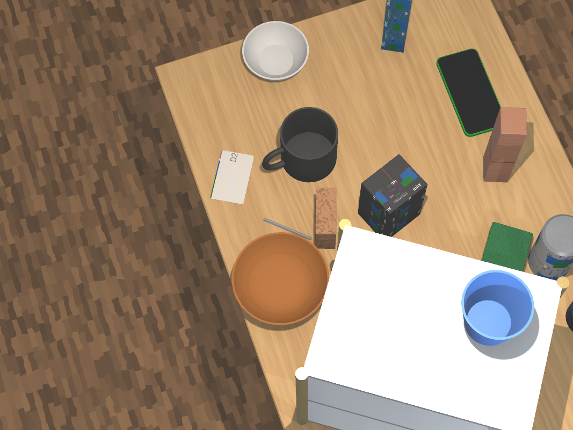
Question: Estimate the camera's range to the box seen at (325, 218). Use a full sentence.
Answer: Along the camera's viewing axis, the box seen at (325, 218) is 1.76 meters out.

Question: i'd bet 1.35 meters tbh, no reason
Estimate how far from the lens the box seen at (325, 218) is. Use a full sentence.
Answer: The box seen at (325, 218) sits 1.76 meters from the camera.

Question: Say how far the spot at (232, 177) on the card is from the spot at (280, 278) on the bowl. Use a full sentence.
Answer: In the real scene, the spot at (232, 177) on the card and the spot at (280, 278) on the bowl are separated by 0.19 meters, point to point.

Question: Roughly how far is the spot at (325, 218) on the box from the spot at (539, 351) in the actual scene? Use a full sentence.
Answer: The spot at (325, 218) on the box and the spot at (539, 351) are 0.43 meters apart.

